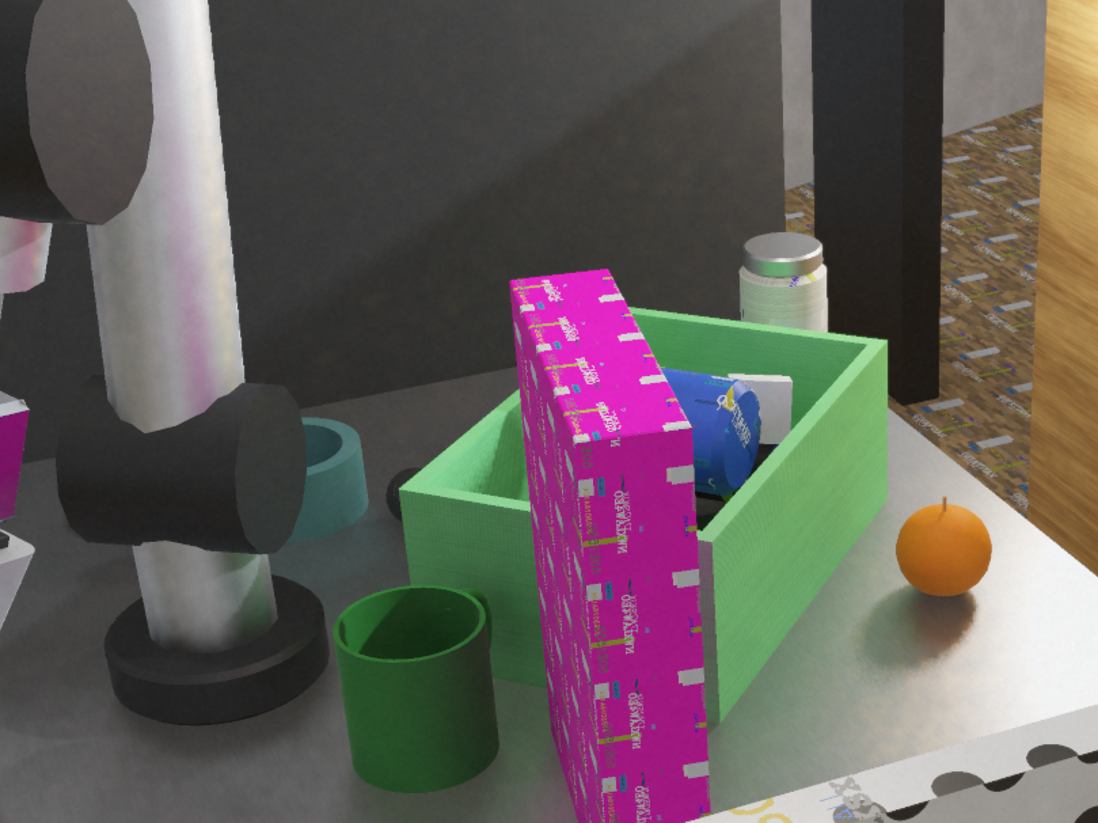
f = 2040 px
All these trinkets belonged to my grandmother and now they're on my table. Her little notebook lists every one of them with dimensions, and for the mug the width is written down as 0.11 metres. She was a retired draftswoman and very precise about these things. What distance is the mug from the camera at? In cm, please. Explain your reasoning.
Physical size ≈ 11.0 cm, as given
Opposite edges: (342, 698), (491, 679)
Apparent size = √((491 − 342)² + (698 − 679)²) = 150 px
Depth = focal length × physical size / apparent size = 2040 × 11.0 / 150 = 149.6 cm
